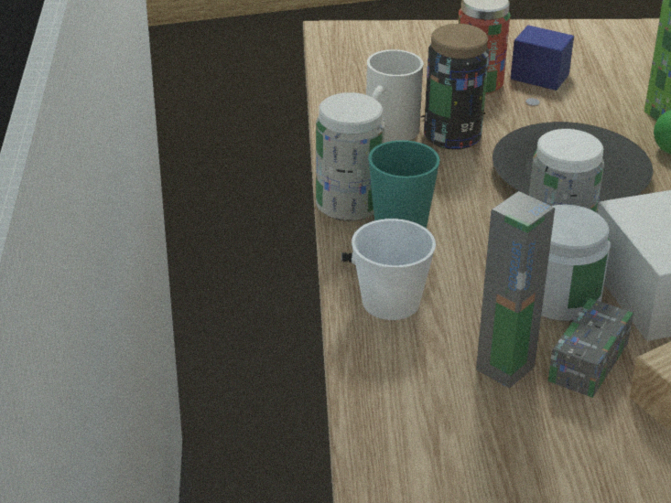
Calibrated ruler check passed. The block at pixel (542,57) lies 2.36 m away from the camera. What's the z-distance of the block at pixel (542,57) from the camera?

2.36 m.

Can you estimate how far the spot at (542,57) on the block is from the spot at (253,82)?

2.48 m.

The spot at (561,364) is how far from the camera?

1.71 m.

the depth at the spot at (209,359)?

3.51 m.

